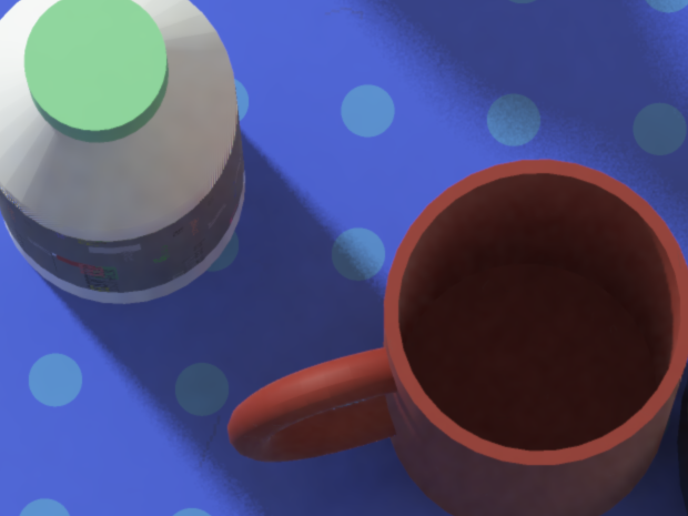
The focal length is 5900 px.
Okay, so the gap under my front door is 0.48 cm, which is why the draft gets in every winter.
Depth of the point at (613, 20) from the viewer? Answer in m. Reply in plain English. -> In camera coordinates, the point at (613, 20) has a depth of 1.37 m.
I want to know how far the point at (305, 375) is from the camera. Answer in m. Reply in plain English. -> The camera depth at the point at (305, 375) is 1.26 m.
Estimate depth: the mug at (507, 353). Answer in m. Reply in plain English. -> In camera coordinates, the mug at (507, 353) has a depth of 1.35 m.
